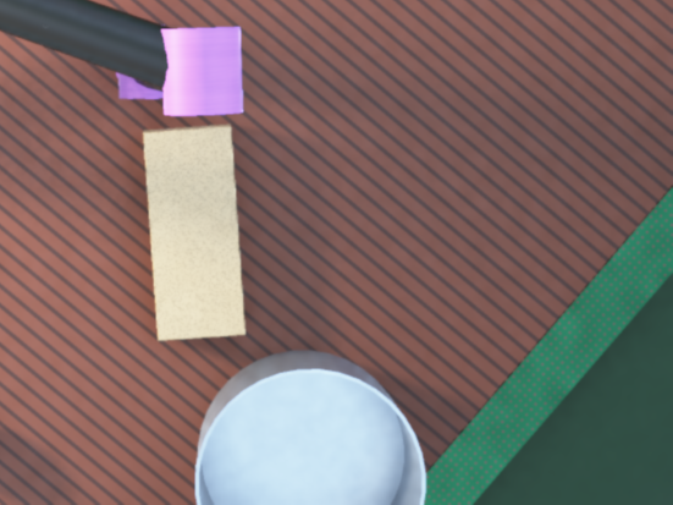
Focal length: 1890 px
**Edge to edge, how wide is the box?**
Approximately 0.08 m.

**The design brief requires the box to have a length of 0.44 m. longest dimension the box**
Approximately 0.19 m.

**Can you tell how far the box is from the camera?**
Approximately 1.7 m.

